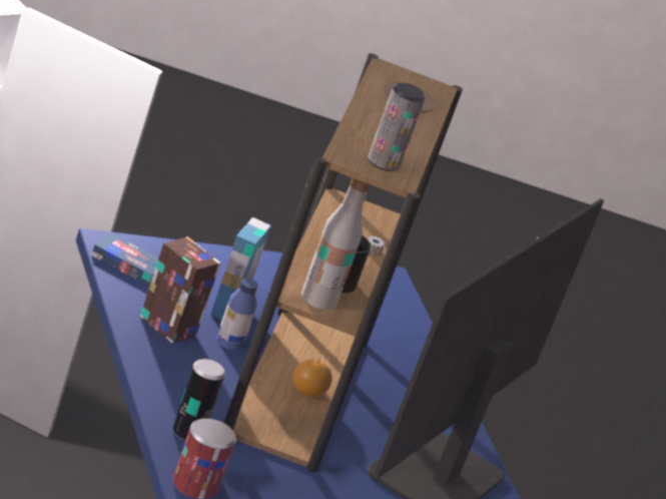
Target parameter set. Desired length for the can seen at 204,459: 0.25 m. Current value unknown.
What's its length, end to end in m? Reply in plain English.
The true length of the can seen at 204,459, not its pixel size, is 0.13 m.
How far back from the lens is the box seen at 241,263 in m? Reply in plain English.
The camera sees the box seen at 241,263 at a depth of 4.28 m.
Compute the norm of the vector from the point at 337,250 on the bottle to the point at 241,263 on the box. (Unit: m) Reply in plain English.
Taking depth into account, the point at 337,250 on the bottle and the point at 241,263 on the box are 0.44 m apart.
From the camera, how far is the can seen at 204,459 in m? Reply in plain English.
The depth at the can seen at 204,459 is 3.82 m.
